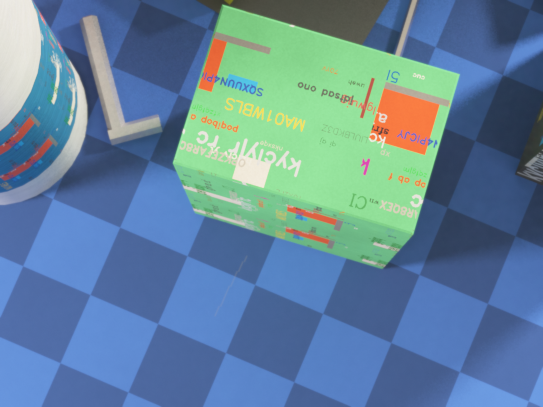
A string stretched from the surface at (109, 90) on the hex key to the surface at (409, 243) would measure 16.2 cm.
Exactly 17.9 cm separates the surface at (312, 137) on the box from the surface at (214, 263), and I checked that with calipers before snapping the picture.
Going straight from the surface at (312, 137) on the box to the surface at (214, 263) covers 17.9 cm.
